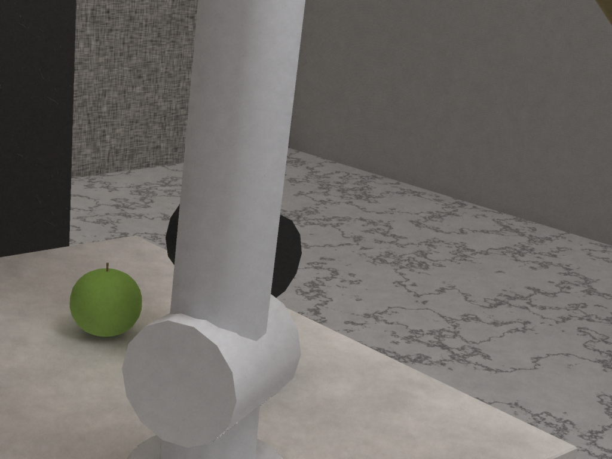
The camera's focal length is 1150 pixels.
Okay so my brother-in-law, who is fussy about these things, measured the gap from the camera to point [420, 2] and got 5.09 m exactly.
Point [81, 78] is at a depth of 4.78 m.
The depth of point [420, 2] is 5.09 m.
